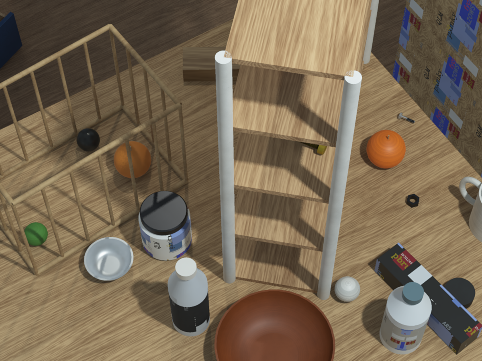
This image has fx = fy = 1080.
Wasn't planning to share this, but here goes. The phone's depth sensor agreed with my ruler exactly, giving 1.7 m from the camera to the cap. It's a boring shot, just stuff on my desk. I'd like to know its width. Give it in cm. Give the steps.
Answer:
Depth = 170.0 cm, as given
Opposite edges: (451, 279), (473, 300)
Size in pixels = sqrt((473 - 451)^2 + (300 - 279)^2) = 30 px
True size = depth * size in pixels / focal length = 170.0 * 30 / 1080 = 4.7 cm
